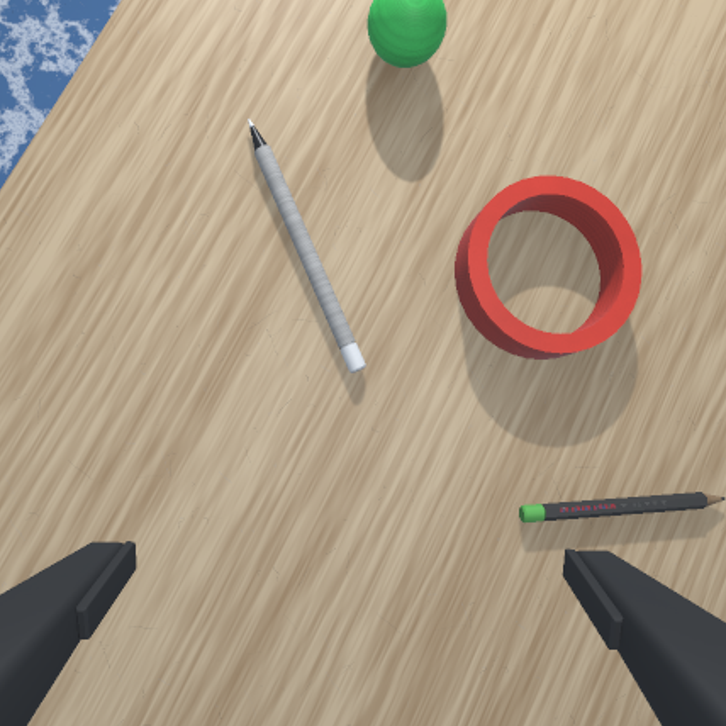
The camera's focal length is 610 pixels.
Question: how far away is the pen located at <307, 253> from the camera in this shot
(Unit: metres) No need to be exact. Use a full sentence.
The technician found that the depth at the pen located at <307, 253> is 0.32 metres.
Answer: Measured from the camera, the pen located at <307, 253> is 0.32 metres away.

